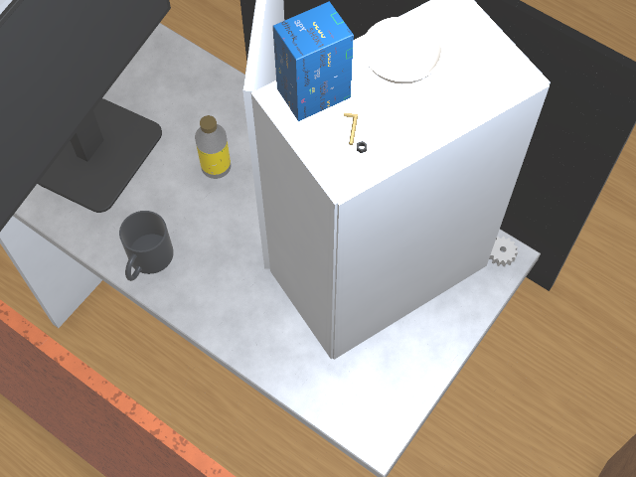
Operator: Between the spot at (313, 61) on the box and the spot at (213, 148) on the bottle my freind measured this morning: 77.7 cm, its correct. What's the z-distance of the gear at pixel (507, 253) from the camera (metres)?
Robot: 2.153
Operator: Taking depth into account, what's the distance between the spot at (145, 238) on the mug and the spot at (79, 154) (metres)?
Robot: 0.267
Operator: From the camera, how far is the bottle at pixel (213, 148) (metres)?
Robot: 2.158
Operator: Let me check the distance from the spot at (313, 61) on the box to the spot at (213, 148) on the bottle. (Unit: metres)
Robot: 0.777
